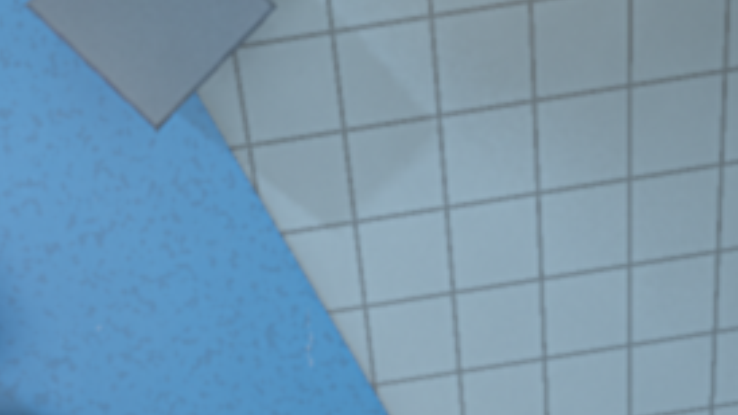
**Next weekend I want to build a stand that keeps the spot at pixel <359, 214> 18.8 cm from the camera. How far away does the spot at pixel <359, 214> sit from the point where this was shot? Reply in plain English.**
Somewhere near 25 cm.

